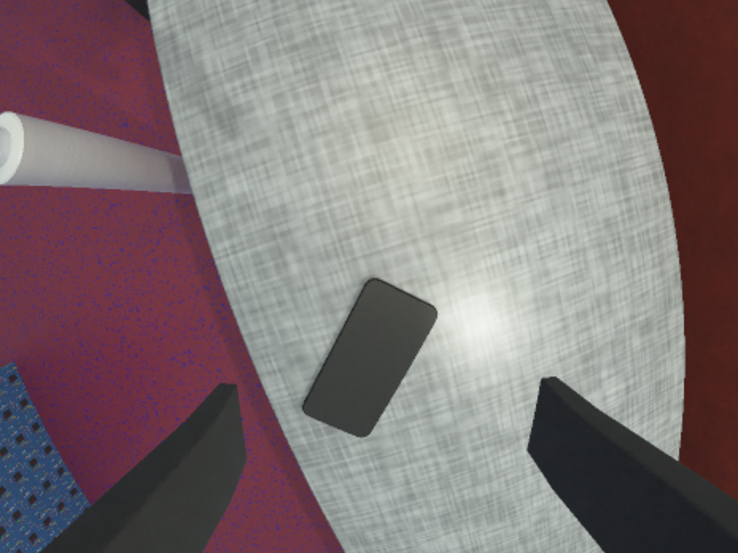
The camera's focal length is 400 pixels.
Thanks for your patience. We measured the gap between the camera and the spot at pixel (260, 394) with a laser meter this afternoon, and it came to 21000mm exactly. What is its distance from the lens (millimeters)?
That 21000mm doesn't fit this picture. I'd estimate 1245mm.

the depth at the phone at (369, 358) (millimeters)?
384mm

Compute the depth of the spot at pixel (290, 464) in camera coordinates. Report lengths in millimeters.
1296mm

